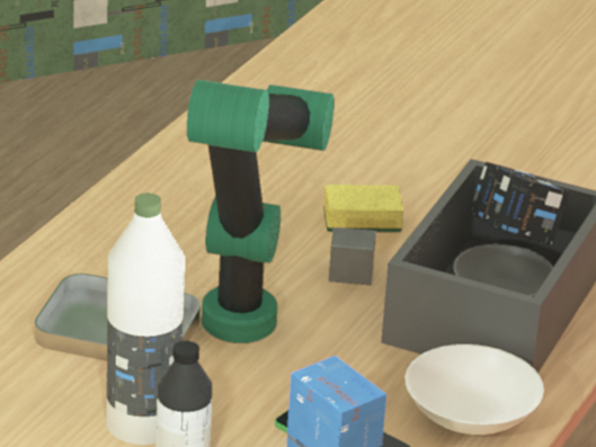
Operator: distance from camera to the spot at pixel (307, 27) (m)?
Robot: 3.72
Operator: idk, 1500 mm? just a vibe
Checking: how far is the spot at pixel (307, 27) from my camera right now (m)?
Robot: 3.72
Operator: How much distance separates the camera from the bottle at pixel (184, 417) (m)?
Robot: 2.64
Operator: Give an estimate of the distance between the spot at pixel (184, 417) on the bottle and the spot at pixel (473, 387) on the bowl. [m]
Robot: 0.42
